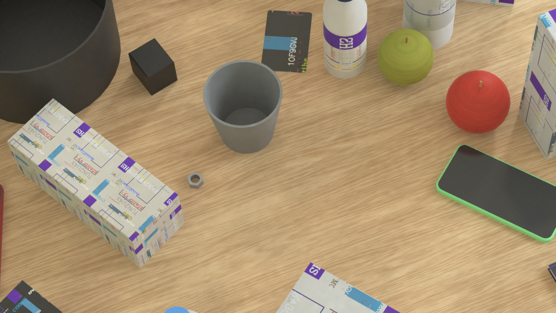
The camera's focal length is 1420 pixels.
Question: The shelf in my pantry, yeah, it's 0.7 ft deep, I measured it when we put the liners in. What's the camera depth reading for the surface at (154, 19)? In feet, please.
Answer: 5.7

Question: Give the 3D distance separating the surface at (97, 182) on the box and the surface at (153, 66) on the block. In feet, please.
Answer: 0.6

